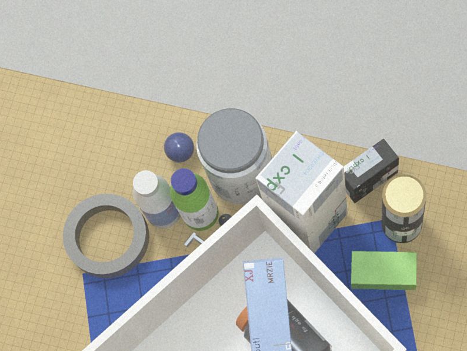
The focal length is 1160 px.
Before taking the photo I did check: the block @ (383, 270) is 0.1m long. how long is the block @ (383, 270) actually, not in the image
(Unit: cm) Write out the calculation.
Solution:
Physical size = 10.0 cm (as stated)
So the length is 10.0 cm.
